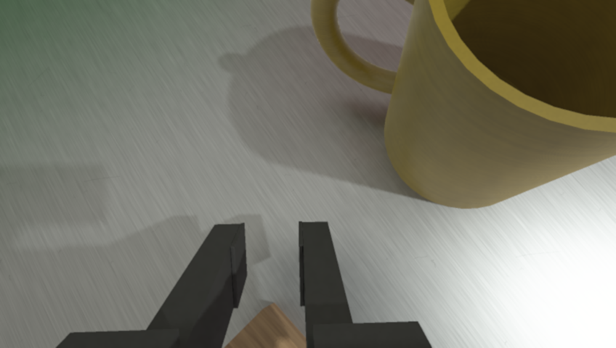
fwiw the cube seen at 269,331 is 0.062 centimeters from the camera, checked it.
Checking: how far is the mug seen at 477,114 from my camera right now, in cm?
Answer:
9.1 centimeters
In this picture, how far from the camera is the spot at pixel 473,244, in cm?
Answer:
17.7 centimeters
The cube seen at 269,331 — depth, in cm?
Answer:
I think there's been a mix-up: it looks like 15.5 centimeters, not 0.062 centimeters.
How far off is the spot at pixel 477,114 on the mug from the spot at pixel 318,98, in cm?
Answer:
11.7 centimeters
